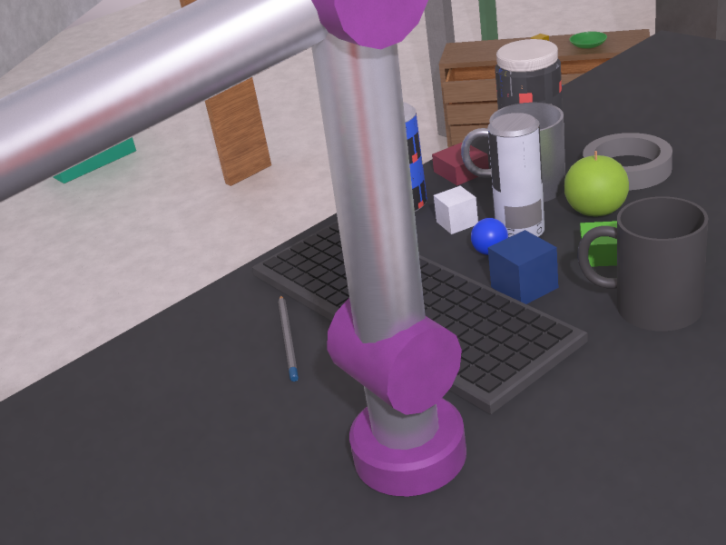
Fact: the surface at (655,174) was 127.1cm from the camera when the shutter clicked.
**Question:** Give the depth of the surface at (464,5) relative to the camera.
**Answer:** roughly 546cm

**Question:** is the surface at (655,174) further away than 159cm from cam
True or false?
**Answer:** false

